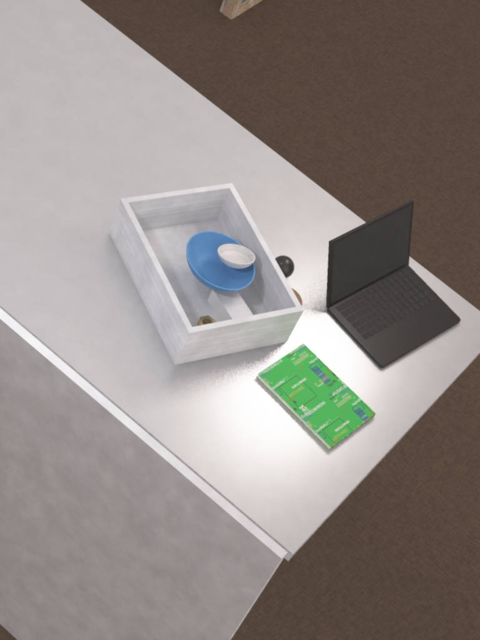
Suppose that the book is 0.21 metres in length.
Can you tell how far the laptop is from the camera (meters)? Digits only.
3.13
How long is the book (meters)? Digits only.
0.21
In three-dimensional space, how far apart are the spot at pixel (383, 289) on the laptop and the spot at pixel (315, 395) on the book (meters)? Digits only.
0.36
